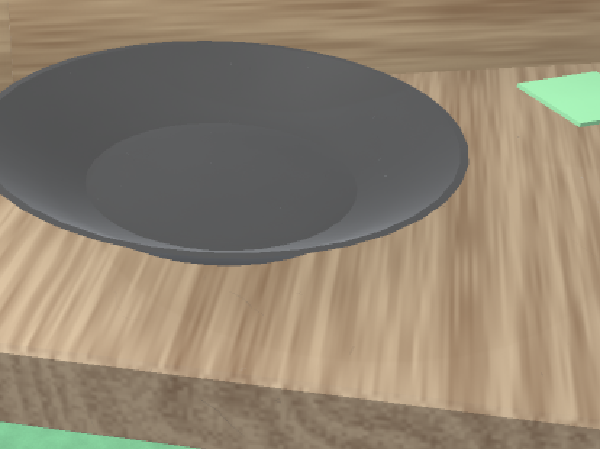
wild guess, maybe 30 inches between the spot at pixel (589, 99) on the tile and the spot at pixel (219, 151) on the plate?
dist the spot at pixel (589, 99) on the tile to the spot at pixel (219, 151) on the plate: 7.1 inches
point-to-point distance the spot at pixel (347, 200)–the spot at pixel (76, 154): 4.1 inches
